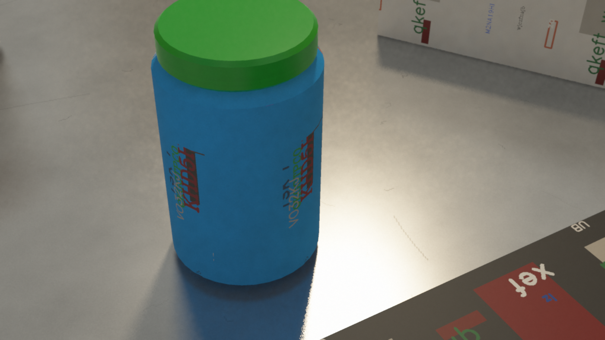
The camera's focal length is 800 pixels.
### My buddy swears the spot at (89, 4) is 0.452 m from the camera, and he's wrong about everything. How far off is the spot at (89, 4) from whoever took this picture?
0.645 m

